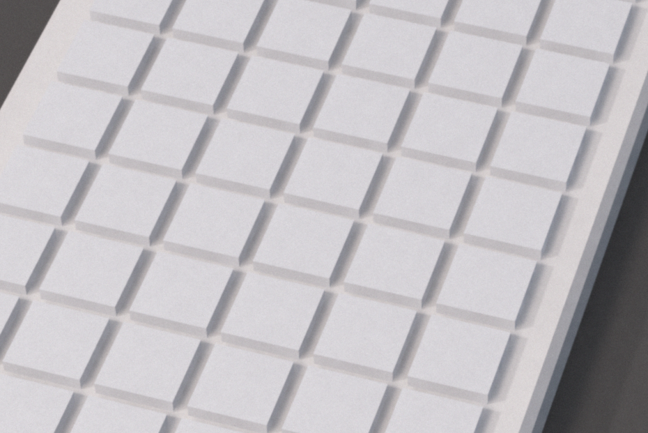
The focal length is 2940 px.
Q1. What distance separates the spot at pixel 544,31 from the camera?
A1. Relative to the camera, the spot at pixel 544,31 sits at a depth of 0.624 metres.

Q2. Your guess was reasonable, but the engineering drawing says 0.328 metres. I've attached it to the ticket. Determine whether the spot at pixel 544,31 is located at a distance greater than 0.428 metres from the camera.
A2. No

